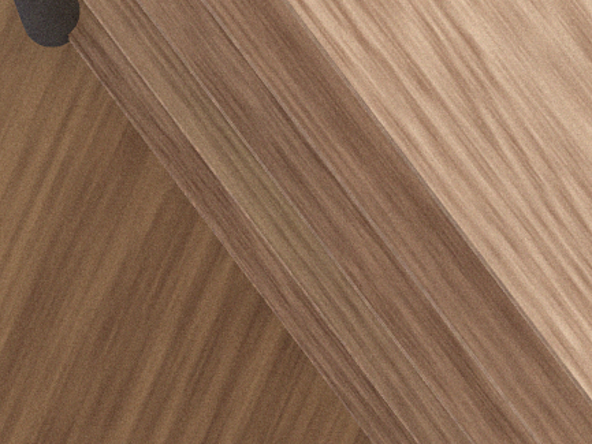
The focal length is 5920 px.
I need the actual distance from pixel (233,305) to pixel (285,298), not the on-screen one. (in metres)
about 0.02 metres
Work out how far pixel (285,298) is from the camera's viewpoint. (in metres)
about 1.73 metres
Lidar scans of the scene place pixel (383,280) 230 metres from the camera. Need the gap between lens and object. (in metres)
About 1.45 metres, going by the photo. Is 230 metres a typo?
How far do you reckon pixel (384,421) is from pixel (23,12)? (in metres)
about 0.16 metres
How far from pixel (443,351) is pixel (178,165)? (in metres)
about 0.31 metres
